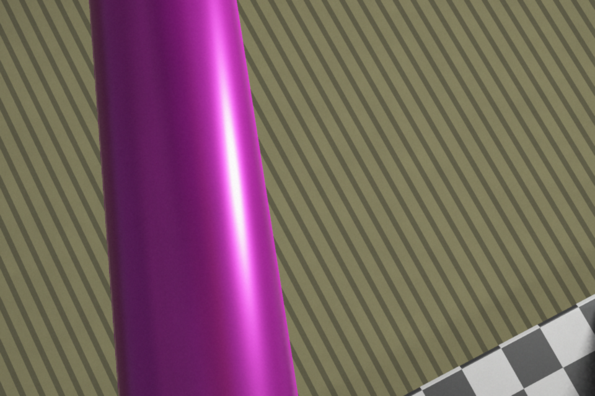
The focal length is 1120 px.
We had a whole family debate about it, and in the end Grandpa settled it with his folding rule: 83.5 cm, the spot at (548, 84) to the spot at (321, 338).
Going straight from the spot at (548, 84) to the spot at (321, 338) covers 83.5 cm.
